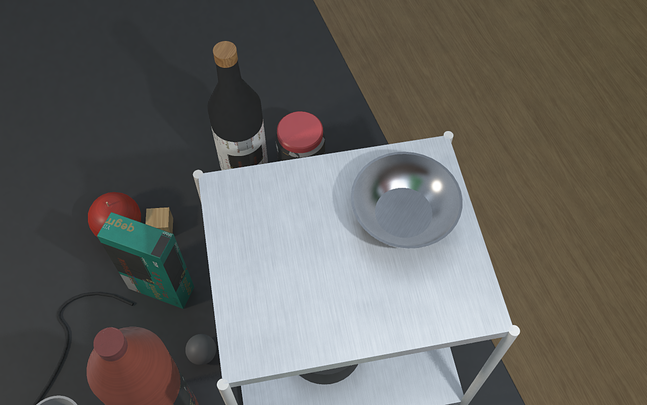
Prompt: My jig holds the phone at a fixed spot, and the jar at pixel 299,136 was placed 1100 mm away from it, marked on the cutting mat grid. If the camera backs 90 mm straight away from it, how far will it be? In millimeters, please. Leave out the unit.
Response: 1190

